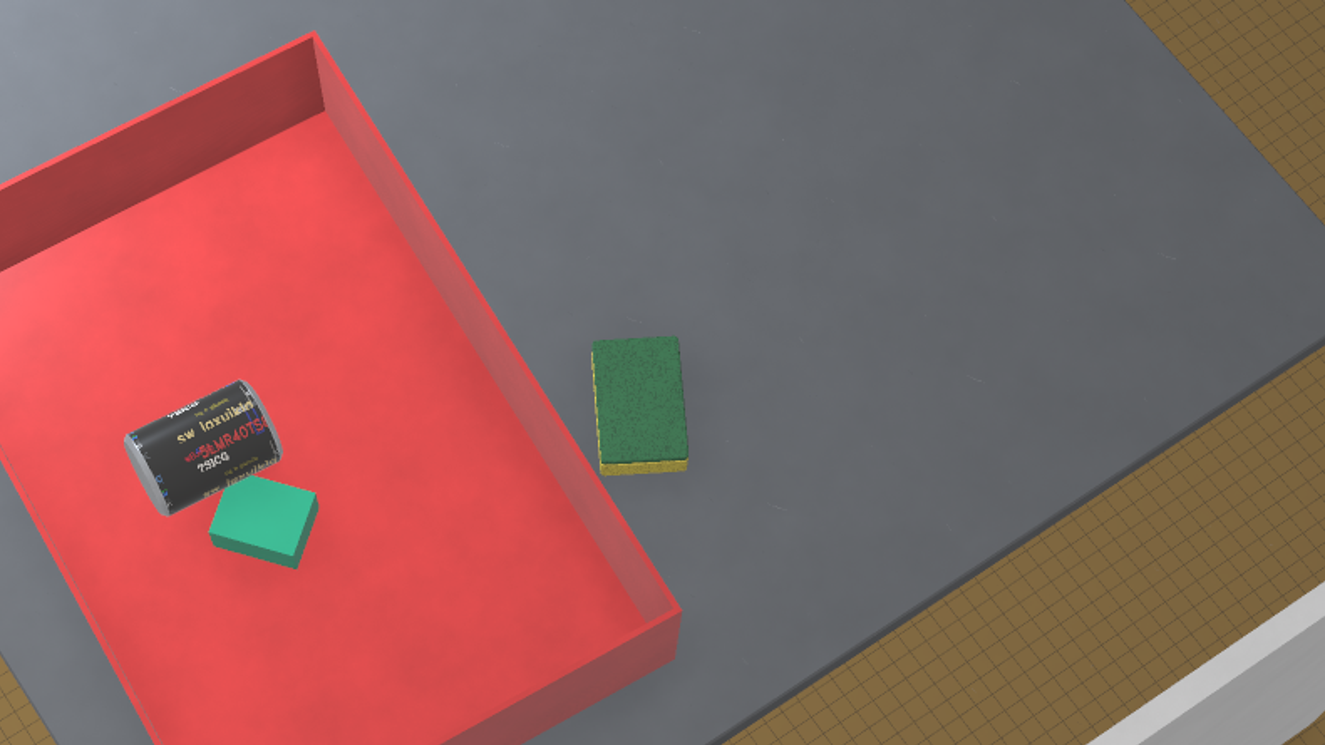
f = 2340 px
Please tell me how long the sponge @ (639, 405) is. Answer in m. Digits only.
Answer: 0.12
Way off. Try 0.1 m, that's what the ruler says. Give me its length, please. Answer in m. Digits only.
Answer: 0.1
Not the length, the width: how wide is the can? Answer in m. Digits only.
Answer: 0.06
